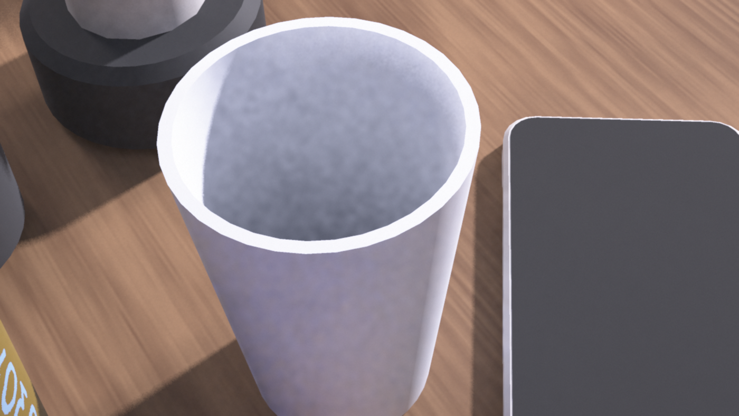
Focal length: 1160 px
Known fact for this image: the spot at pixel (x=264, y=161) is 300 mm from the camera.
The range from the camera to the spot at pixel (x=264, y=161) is 300 mm.
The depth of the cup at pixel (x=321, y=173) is 310 mm.
